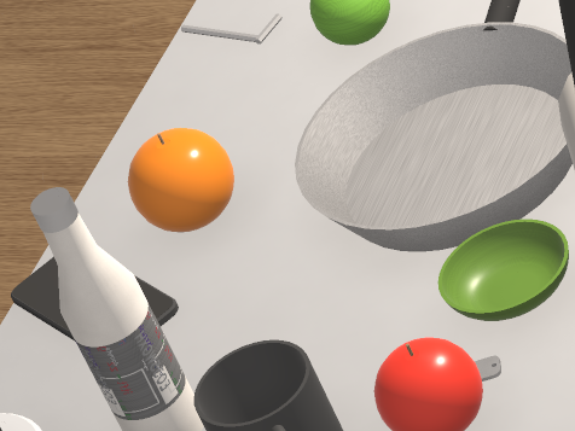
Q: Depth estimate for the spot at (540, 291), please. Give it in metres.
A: 3.32
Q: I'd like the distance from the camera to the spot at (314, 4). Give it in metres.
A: 3.67
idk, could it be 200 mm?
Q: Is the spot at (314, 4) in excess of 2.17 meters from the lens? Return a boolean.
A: True
